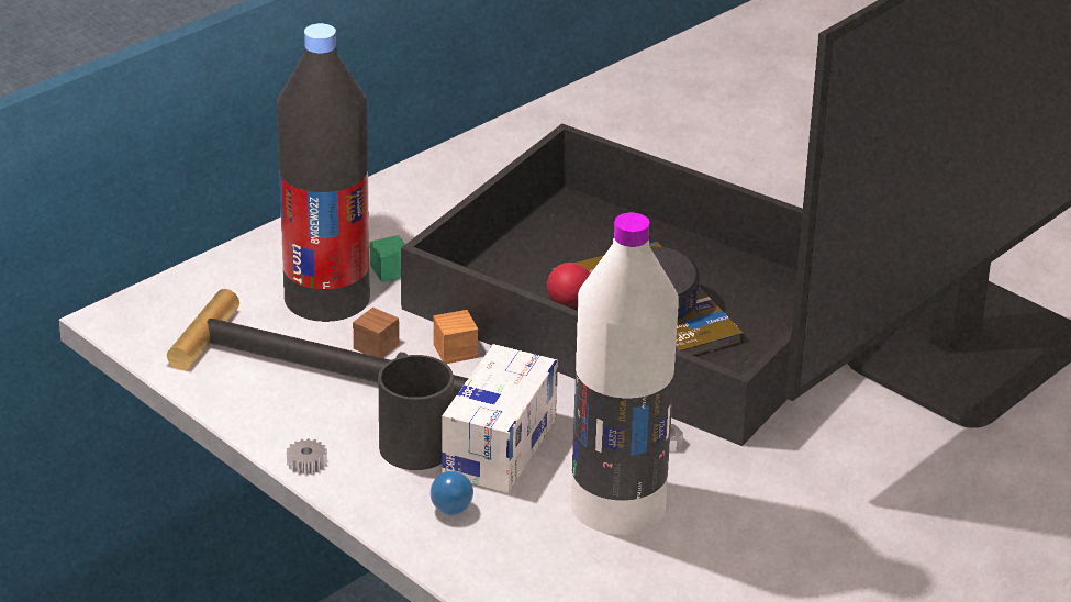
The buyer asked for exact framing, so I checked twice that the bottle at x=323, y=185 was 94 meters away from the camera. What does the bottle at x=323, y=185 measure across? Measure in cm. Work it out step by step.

94 meters can't be right, so I'll go by the picture.
Depth ≈ 257.0 cm
Opposite edges: (279, 174), (367, 171)
Apparent size = √((367 - 279)² + (174 - 171)²) = 88 px
Focal length ≈ 2610 px
True size = depth × apparent size / focal length = 257.0 × 88 / 2610 = 8.7 cm
